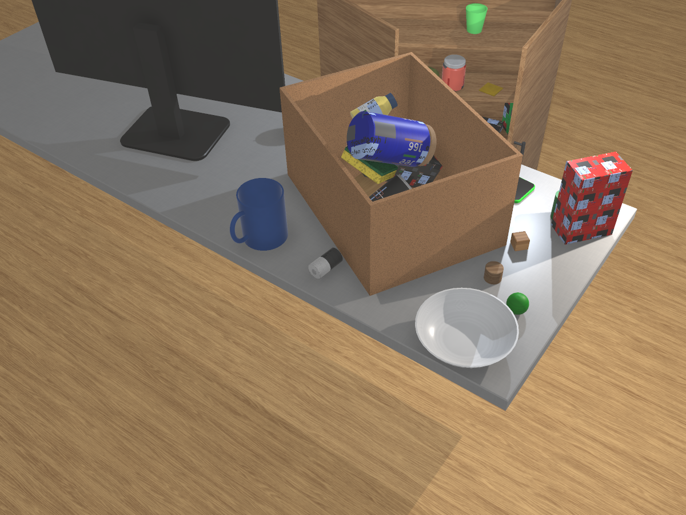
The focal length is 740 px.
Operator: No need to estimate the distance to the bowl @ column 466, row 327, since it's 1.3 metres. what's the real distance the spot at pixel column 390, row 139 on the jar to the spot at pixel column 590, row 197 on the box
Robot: The vector from the spot at pixel column 390, row 139 on the jar to the spot at pixel column 590, row 197 on the box has a length of 0.39 metres.
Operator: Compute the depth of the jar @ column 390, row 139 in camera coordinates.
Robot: The jar @ column 390, row 139 is at a depth of 1.32 metres.
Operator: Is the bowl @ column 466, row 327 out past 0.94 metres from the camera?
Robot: Yep
